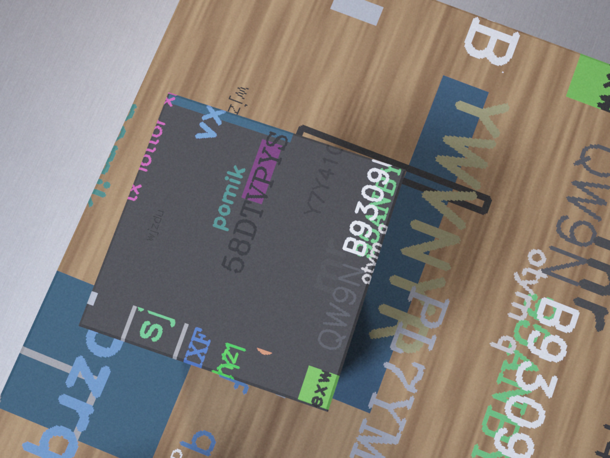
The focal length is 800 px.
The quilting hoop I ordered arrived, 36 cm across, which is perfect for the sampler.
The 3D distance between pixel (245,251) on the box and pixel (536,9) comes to 123.3 cm.
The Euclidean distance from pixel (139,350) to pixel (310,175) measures 21.6 cm.
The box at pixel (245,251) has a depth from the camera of 22.1 cm.
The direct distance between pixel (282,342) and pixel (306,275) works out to 1.9 cm.
